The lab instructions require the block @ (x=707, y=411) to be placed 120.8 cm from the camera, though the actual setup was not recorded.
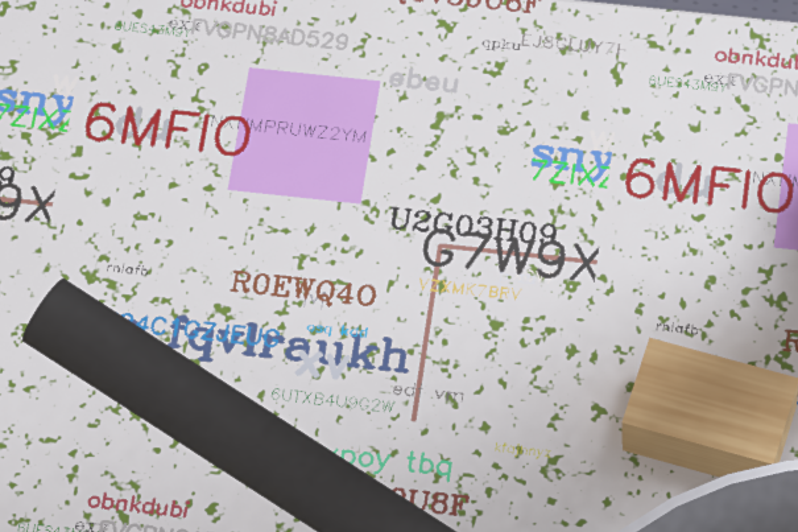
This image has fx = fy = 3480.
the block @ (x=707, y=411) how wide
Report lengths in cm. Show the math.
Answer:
Distance ≈ 109.4 cm
Endpoints: (632, 393), (786, 435)
Span in the image = √((786 − 632)² + (435 − 393)²) = 160 px
Real span = distance × span in the image / focal length = 109.4 × 160 / 3480 = 5.0 cm
